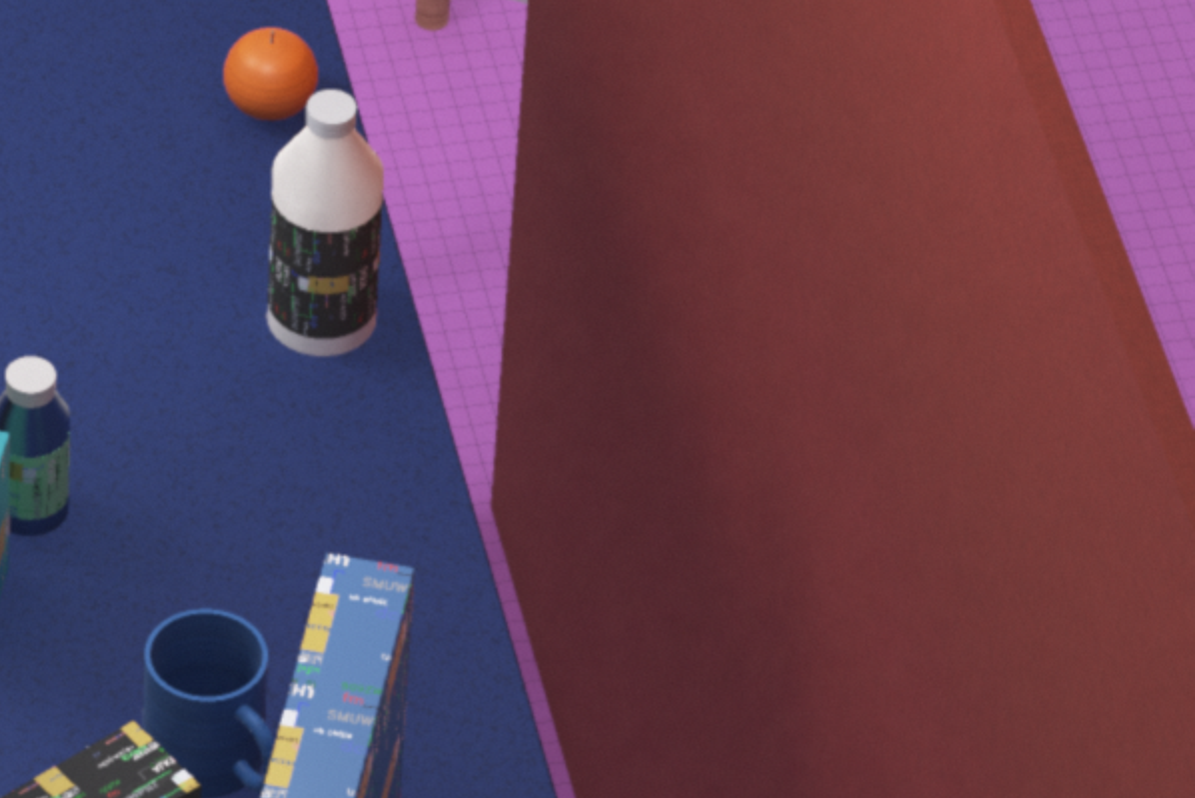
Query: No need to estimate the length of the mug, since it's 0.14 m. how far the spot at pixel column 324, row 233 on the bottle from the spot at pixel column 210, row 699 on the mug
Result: A string stretched from the spot at pixel column 324, row 233 on the bottle to the spot at pixel column 210, row 699 on the mug would measure 0.47 m.
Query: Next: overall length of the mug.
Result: The true length of the mug, not its pixel size, is 0.14 m.
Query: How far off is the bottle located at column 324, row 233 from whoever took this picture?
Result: Measured from the camera, the bottle located at column 324, row 233 is 5.91 m away.
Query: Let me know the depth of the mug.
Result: The distance between the lens and the mug is 5.61 m.
